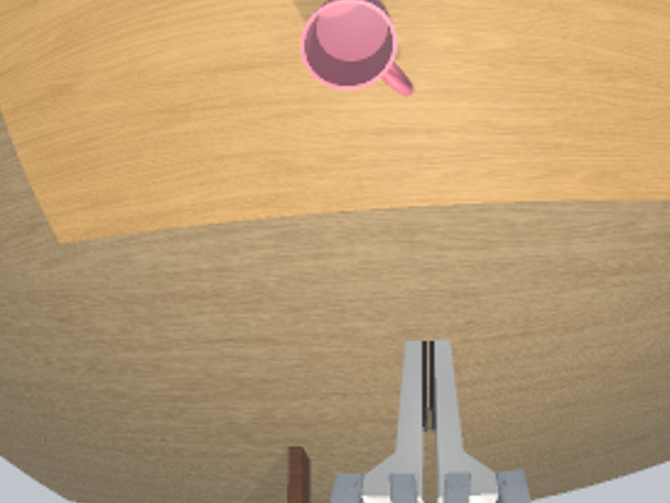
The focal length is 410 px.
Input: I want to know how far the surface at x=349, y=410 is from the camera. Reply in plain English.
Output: In camera coordinates, the surface at x=349, y=410 has a depth of 1991 mm.
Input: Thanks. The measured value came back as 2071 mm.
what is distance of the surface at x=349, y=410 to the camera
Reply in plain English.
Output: The depth of the surface at x=349, y=410 is 2071 mm.
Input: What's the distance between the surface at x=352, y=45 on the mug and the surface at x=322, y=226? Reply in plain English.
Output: A straight line from the surface at x=352, y=45 on the mug to the surface at x=322, y=226 would be 961 mm long.
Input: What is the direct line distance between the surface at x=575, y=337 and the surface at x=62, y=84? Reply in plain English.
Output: Measured in 3D, the distance from the surface at x=575, y=337 to the surface at x=62, y=84 is 2015 mm.
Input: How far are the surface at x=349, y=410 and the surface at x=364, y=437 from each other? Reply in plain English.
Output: The straight-line distance between the surface at x=349, y=410 and the surface at x=364, y=437 is 365 mm.
